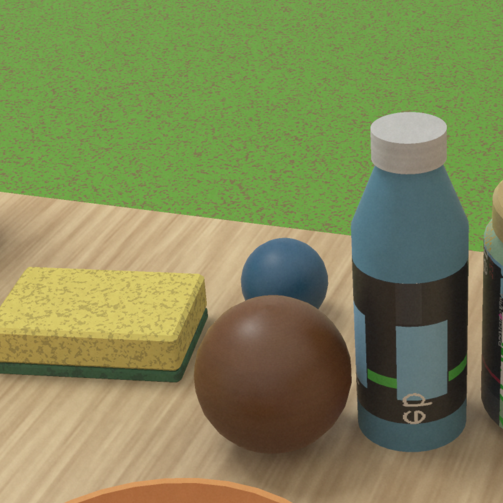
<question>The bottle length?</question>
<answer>0.146m.</answer>
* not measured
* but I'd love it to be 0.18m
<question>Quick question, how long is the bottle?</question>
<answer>0.146m.</answer>
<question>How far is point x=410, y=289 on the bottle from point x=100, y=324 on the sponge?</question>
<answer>0.167m.</answer>
